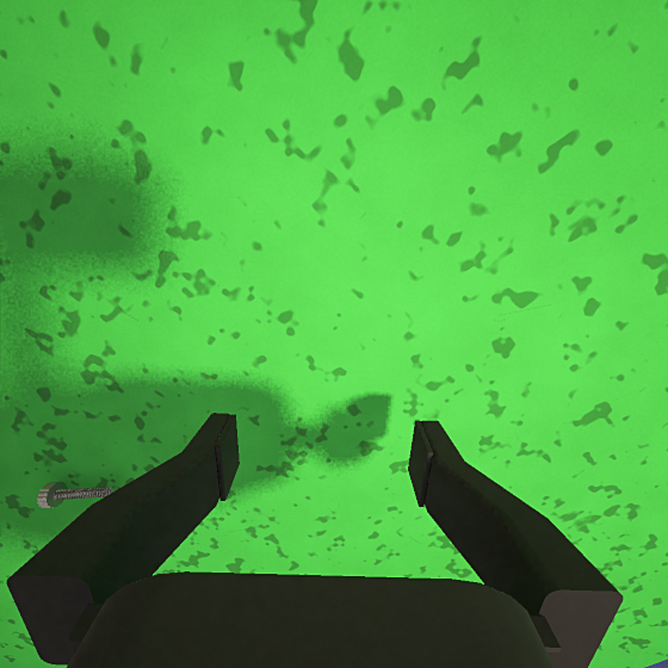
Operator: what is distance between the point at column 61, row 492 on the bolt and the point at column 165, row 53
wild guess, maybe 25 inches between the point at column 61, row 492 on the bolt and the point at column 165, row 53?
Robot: Roughly 7.8 inches in a straight line.
